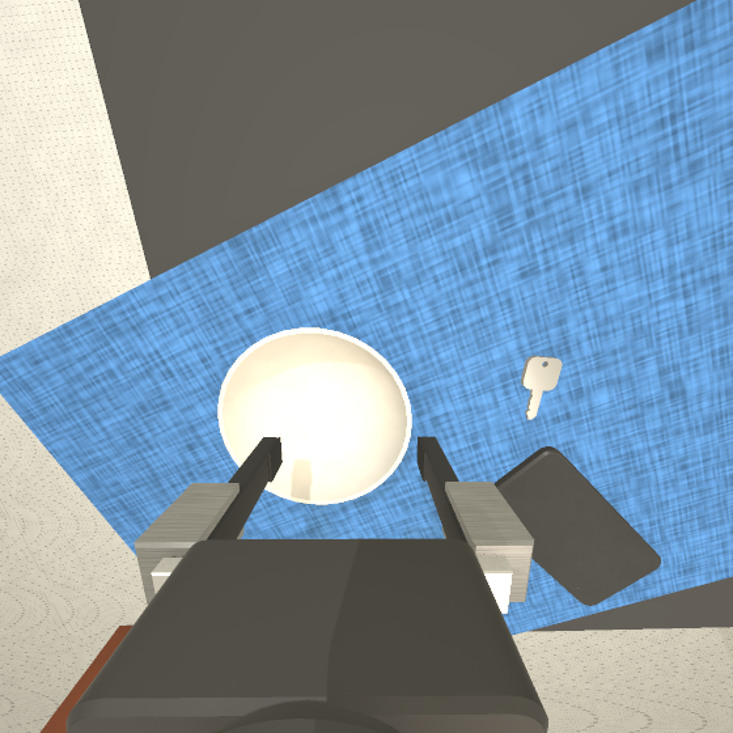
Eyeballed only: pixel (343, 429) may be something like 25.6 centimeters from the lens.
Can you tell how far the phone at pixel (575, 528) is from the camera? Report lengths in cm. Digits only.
22.3
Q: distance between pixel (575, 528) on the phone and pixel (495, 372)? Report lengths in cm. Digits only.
14.9
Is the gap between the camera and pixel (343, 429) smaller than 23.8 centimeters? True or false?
true
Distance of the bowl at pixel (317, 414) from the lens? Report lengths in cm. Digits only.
20.4
